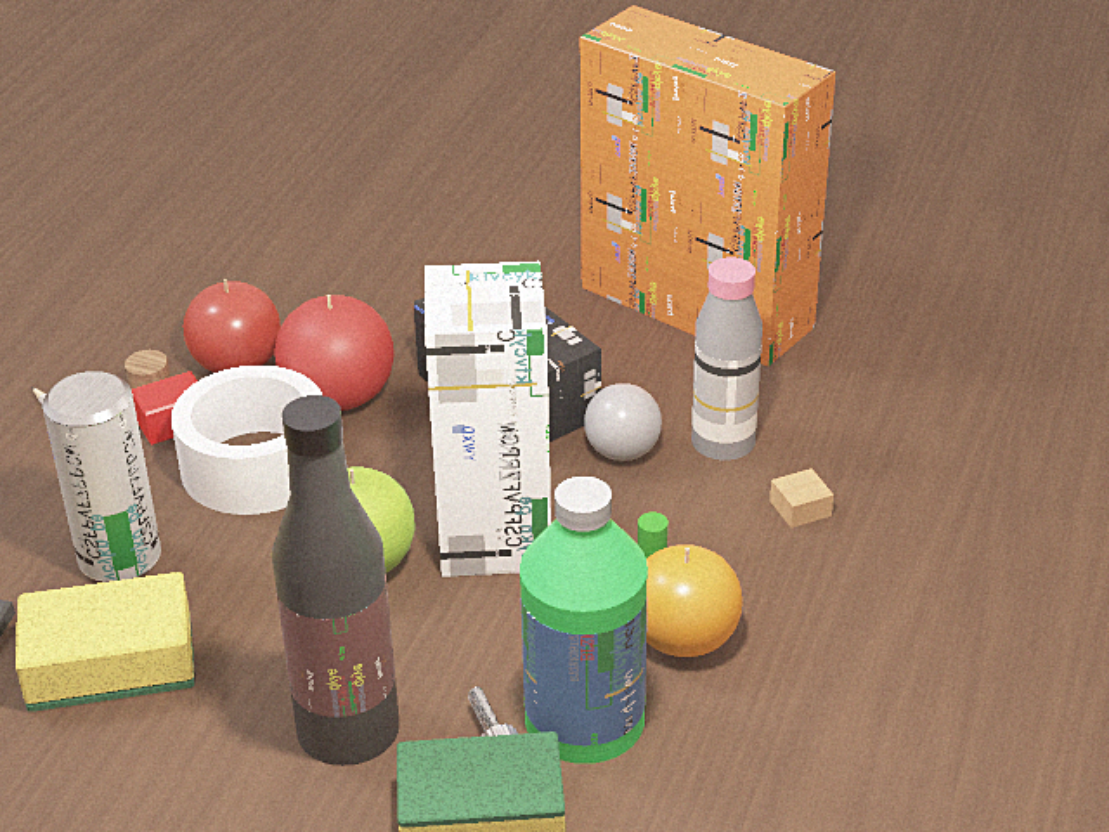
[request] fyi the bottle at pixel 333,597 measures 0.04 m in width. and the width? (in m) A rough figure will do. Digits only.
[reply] 0.04
